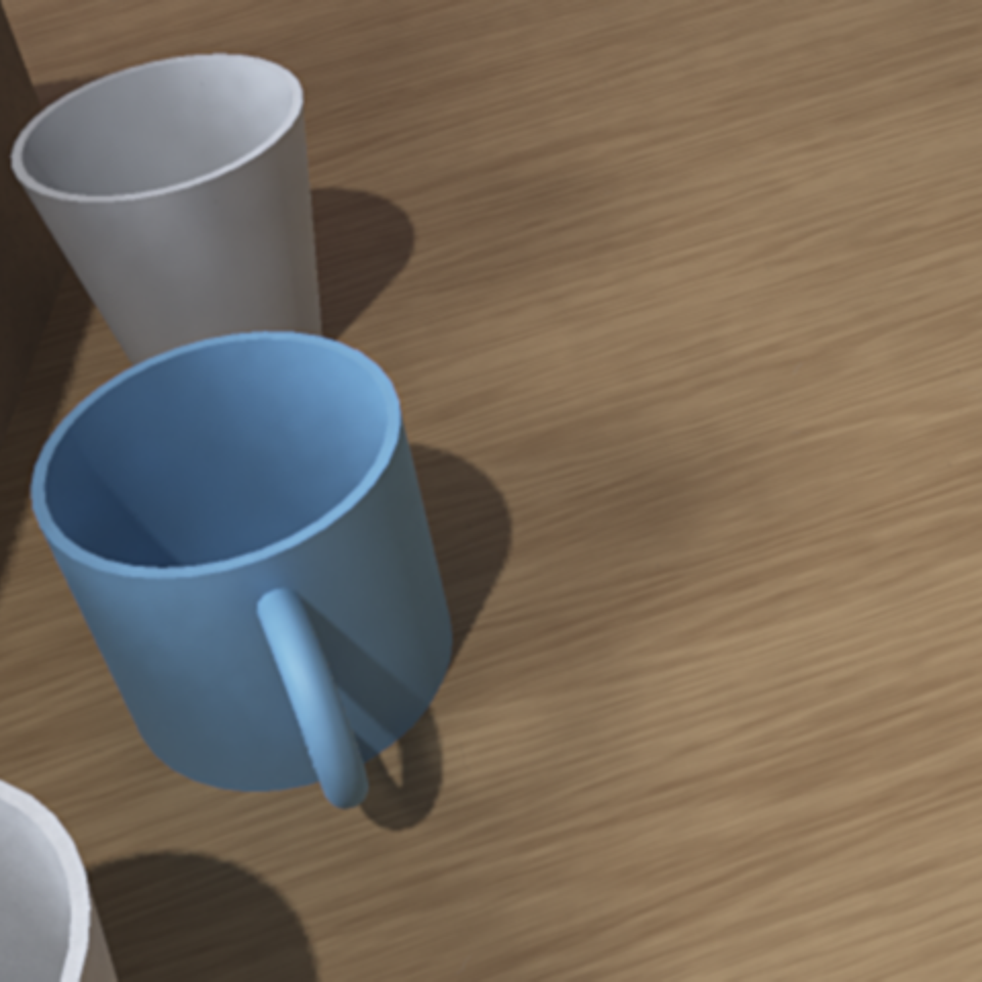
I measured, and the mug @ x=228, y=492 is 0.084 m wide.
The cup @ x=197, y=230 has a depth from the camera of 0.426 m.
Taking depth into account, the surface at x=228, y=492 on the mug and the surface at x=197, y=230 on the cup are 0.08 m apart.
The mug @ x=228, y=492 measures 0.084 m across.
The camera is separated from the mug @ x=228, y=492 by 0.406 m.
